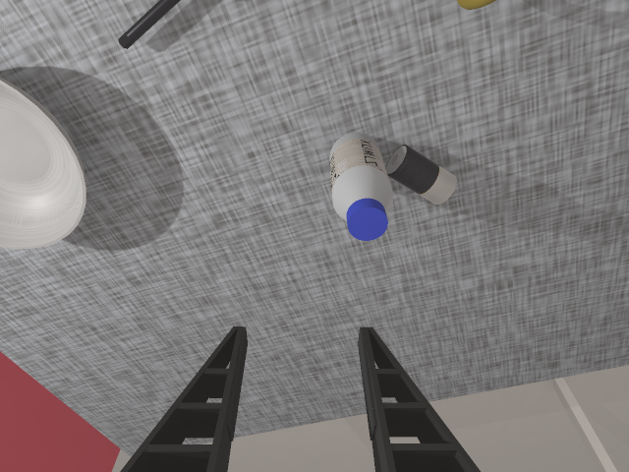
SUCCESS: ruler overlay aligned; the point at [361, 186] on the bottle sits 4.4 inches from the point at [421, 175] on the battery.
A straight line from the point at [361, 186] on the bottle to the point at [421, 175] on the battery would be 4.4 inches long.
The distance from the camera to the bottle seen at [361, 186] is 14.8 inches.
